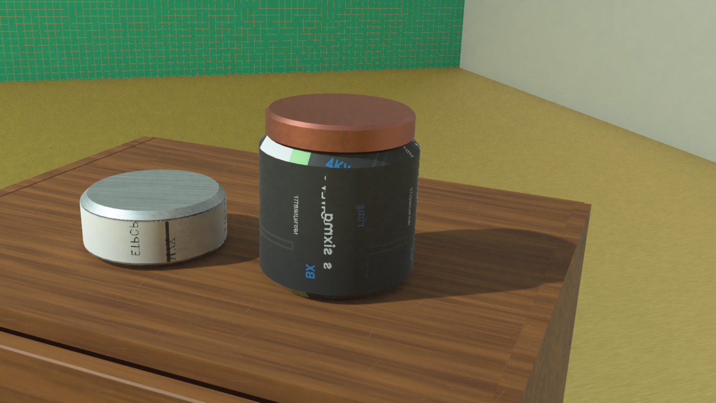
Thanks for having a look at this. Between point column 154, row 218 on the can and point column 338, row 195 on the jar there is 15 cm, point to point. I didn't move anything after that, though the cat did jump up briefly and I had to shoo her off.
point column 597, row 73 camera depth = 390.2 cm
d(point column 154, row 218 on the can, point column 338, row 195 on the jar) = 15 cm
